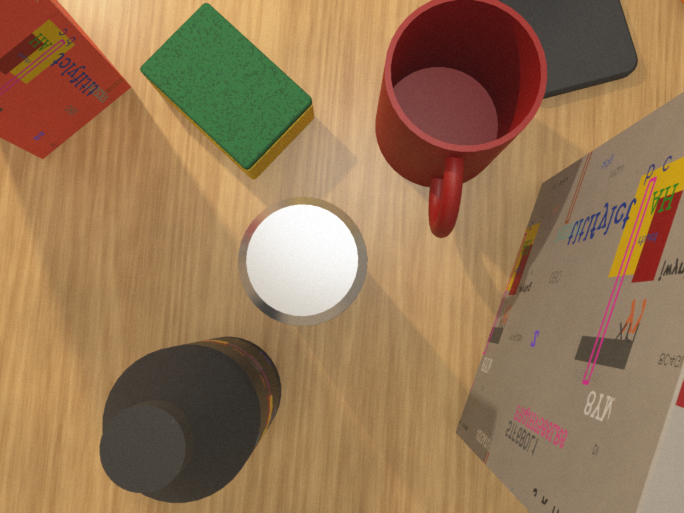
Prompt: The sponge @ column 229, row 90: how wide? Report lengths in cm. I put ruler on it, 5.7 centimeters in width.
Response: 5.7 cm

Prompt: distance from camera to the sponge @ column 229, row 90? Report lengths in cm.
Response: It's 36.8 cm away.

